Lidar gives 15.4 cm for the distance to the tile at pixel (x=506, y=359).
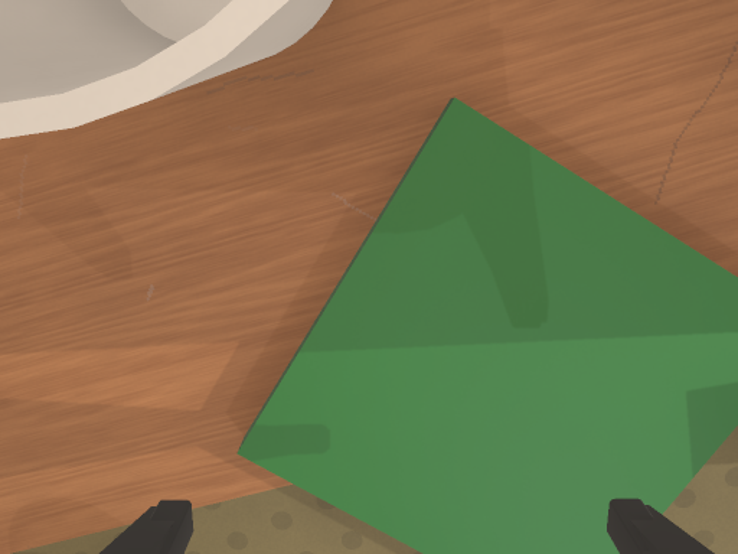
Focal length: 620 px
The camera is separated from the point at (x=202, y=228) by 15.7 cm.
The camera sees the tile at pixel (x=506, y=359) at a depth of 15.4 cm.
